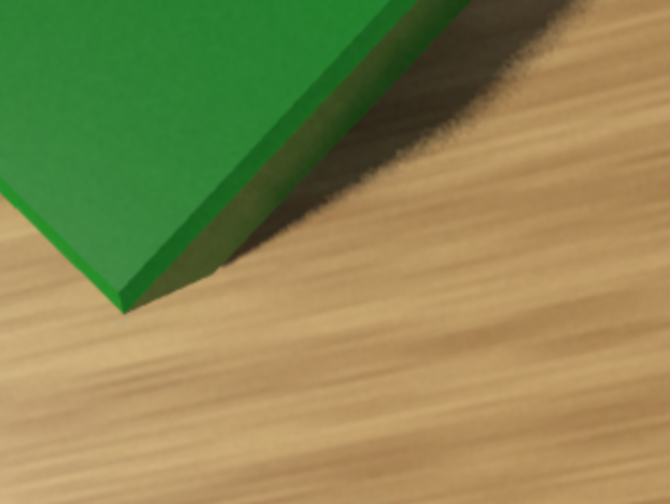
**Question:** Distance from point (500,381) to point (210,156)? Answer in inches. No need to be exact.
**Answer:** I'd say 2 inches.

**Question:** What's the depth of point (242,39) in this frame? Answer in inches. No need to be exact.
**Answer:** Close to 4 inches.

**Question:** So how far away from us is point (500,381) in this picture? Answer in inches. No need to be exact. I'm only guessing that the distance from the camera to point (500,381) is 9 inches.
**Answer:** Depth: 5 inches.

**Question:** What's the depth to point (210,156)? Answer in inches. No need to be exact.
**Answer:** It's roughly 4 inches from the lens.

